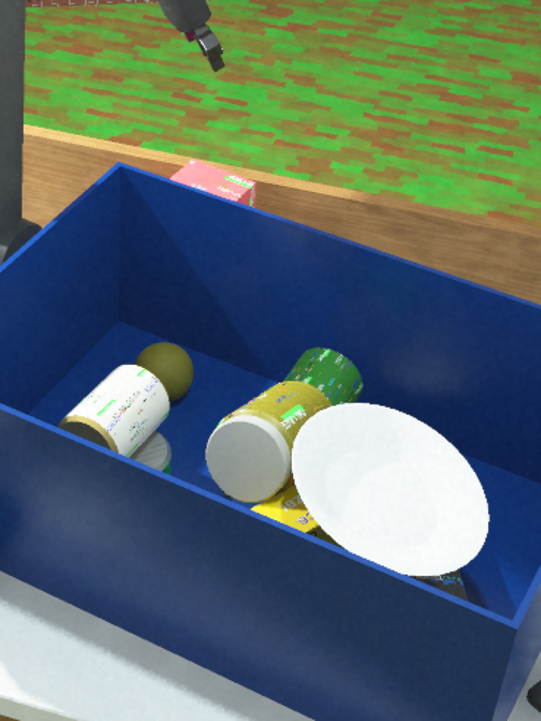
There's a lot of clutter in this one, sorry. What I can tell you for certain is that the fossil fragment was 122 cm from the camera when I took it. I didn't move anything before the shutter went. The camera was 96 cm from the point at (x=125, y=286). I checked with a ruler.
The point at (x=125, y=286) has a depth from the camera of 96 cm.
